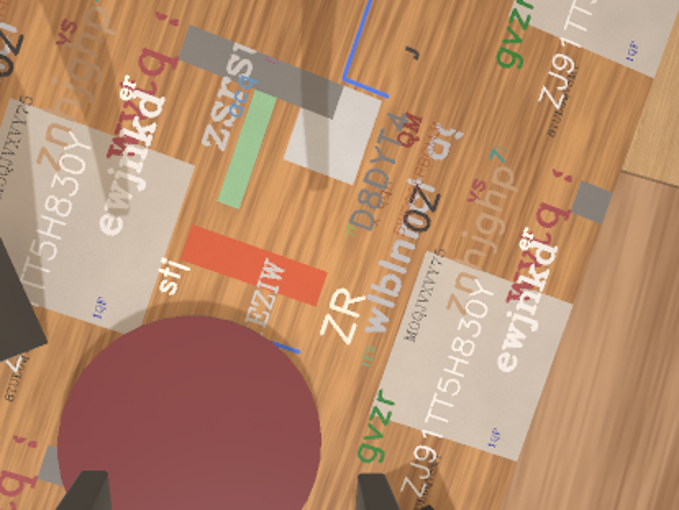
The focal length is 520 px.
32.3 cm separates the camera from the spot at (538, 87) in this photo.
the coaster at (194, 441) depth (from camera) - 26.4 cm
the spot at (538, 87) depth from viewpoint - 32.3 cm
